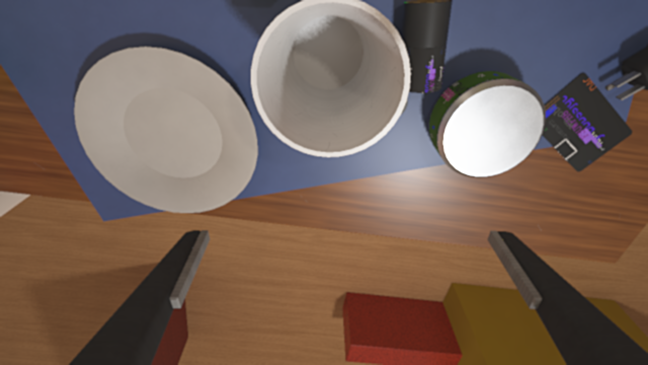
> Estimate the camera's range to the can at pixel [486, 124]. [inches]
Roughly 10.5 inches
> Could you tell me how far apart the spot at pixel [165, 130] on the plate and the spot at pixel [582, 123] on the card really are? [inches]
Roughly 14.7 inches
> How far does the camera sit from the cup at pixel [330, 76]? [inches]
Roughly 10.9 inches
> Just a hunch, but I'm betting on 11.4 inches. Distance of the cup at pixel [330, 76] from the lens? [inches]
Roughly 10.9 inches
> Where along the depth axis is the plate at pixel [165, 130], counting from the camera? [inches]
Roughly 11.9 inches
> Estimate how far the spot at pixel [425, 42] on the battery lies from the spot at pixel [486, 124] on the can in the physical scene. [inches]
Roughly 3.2 inches
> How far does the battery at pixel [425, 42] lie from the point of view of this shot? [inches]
Roughly 9.4 inches
